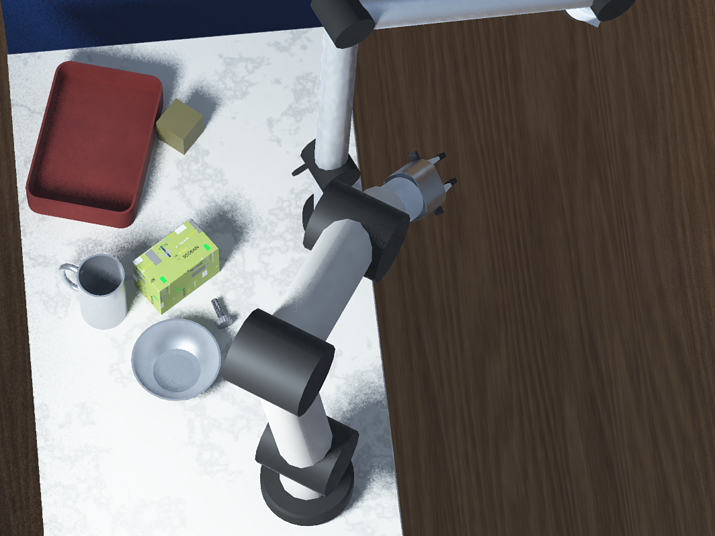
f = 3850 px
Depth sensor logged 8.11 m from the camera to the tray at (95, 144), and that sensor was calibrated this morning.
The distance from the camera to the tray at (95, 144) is 8.11 m.
